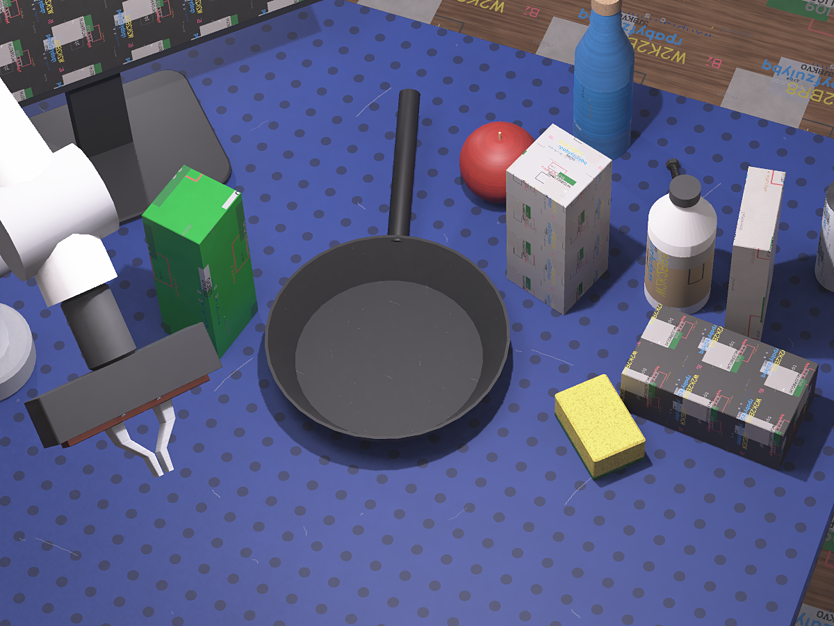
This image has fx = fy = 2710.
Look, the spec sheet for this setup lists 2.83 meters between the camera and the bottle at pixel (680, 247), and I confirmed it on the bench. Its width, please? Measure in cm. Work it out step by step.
Depth: about 283.0 cm (from the question)
Endpoints: (647, 240), (714, 246)
Size in pixels = sqrt((714 - 647)^2 + (246 - 240)^2) = 67 px
Actual size = depth * size in pixels / focal length = 283.0 * 67 / 2710 = 7.0 cm
